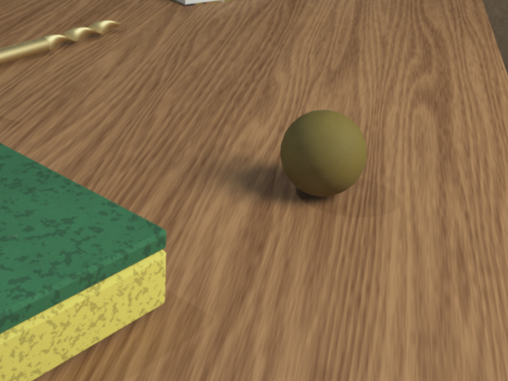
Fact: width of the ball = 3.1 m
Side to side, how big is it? About 3.1 cm, going by the photo. Is 3.1 m a typo?
